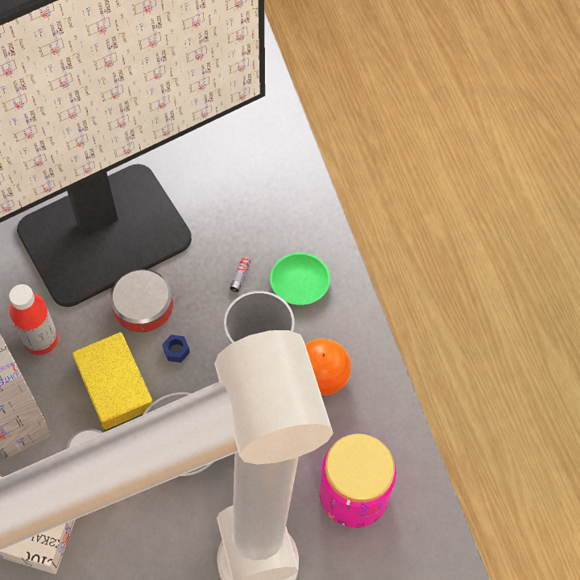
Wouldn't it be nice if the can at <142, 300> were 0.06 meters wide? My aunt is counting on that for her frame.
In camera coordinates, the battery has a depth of 1.47 meters.
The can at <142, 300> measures 0.08 meters across.
